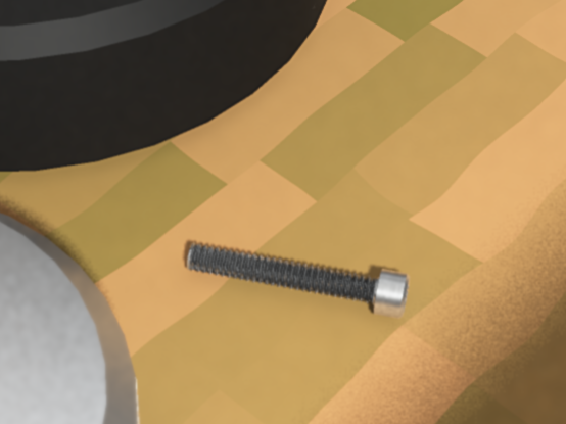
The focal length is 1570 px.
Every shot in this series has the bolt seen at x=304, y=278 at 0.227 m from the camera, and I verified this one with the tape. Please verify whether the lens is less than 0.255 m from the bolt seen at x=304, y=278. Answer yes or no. yes
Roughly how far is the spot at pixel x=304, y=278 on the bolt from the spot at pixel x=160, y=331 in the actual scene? 0.022 m
